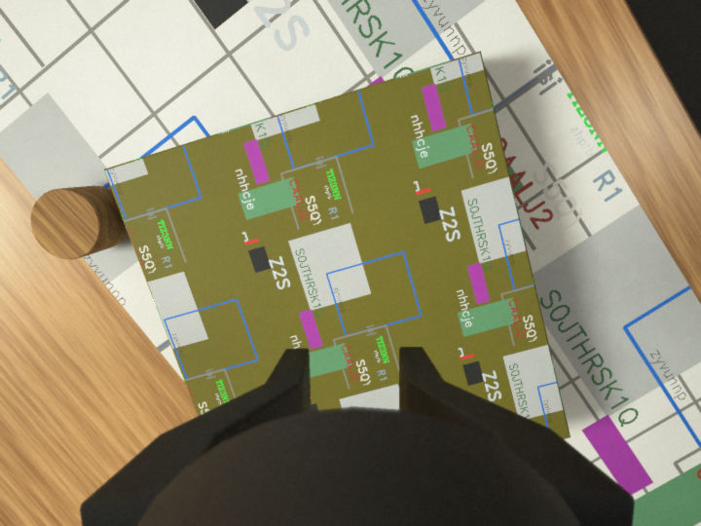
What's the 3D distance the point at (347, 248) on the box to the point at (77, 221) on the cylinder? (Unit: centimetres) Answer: 12.1 centimeters.
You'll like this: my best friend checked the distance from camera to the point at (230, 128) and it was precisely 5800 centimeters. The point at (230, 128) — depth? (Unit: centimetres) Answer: Roughly 24.1 centimeters. The 5800 centimeters figure must have the wrong number or unit.
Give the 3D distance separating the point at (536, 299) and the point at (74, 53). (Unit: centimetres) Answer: 24.6 centimeters.
